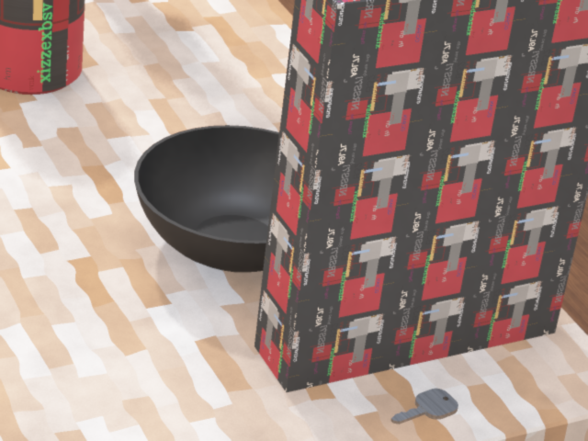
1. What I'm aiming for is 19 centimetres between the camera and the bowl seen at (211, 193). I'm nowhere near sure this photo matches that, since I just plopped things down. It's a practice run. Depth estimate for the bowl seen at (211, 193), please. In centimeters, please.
135.8 centimetres
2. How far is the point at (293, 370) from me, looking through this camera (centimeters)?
118.1 centimetres
